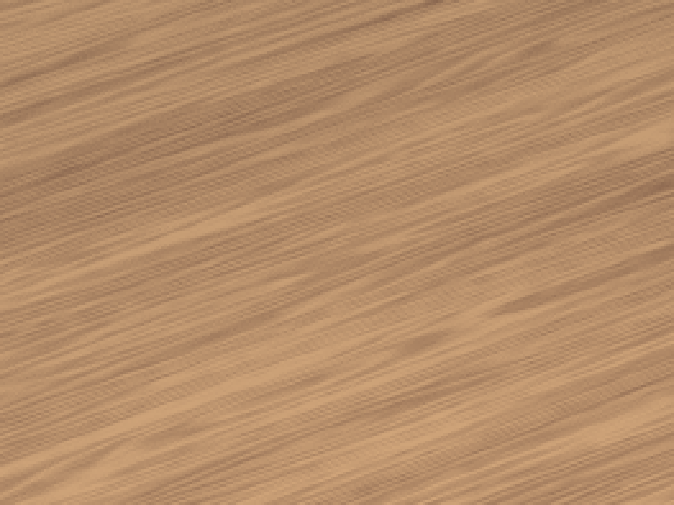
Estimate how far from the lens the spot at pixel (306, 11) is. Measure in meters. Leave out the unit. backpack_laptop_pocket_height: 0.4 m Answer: 2.2
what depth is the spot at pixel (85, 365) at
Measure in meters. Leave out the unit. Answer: 2
